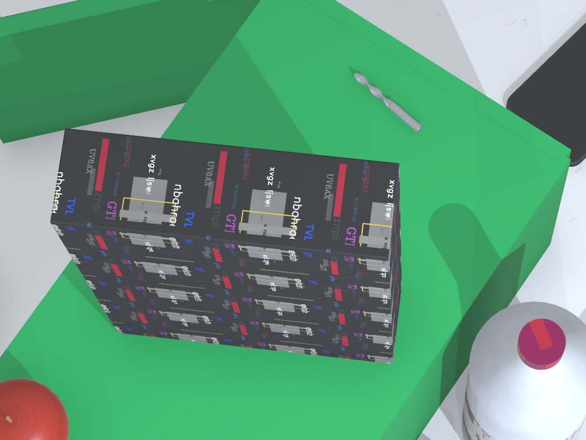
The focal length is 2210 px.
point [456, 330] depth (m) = 1.5
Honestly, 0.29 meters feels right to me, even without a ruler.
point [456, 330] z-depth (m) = 1.5
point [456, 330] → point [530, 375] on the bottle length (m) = 0.09
